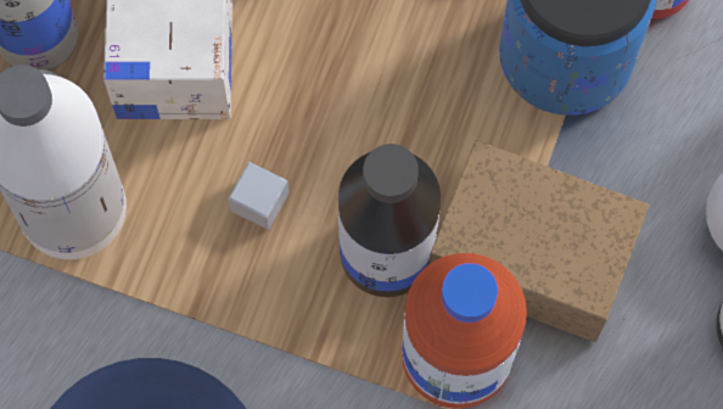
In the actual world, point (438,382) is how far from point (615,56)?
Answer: approx. 21.8 cm
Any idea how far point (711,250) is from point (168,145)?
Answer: approx. 34.6 cm
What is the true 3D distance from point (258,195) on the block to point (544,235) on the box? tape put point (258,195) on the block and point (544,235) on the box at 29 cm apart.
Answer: 29 cm
